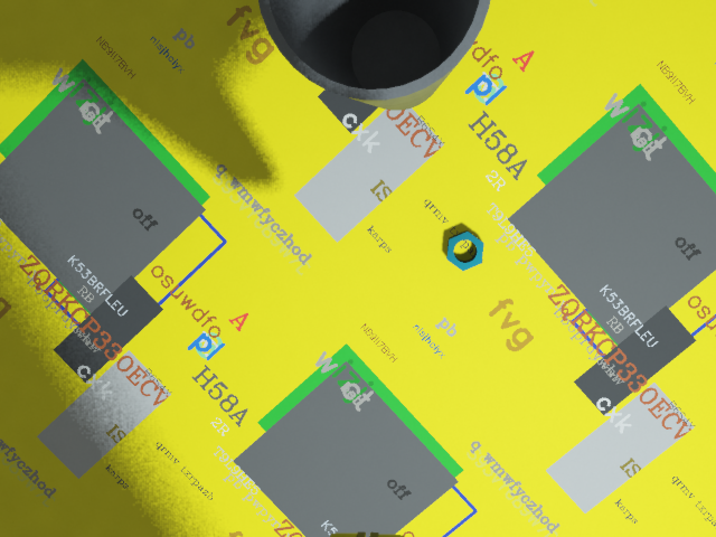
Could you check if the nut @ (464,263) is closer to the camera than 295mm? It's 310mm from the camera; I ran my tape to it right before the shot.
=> no
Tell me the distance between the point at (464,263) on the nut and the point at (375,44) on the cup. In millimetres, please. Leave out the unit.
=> 115
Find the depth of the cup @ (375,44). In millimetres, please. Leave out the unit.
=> 306
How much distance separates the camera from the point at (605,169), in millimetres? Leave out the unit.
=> 305
